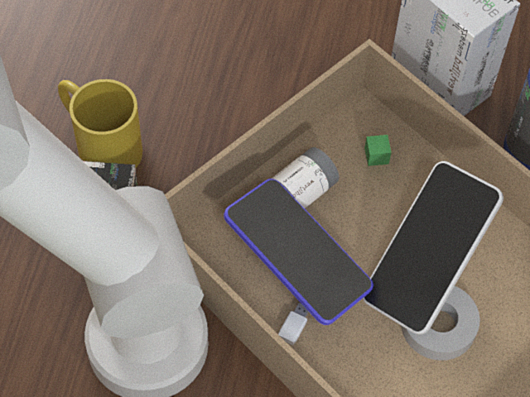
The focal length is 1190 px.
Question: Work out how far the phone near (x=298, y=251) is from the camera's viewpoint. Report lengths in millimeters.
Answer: Around 1115 millimetres.

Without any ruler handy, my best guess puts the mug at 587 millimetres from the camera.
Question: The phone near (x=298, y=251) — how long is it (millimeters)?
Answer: Estimated 146 millimetres.

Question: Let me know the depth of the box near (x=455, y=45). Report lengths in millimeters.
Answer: That's 1153 millimetres.

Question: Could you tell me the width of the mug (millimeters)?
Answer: It measures about 64 millimetres.

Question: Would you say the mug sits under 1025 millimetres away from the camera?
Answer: No

